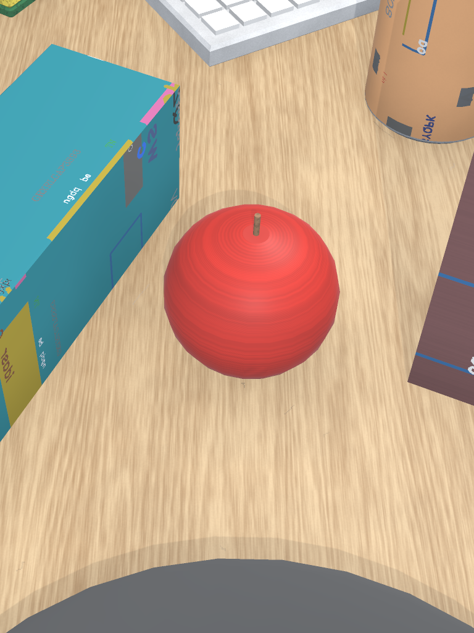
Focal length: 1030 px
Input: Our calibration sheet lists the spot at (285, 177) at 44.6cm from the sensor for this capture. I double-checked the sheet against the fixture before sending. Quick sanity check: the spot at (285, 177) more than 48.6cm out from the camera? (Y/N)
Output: N
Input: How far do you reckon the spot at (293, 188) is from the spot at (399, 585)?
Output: 18.5cm
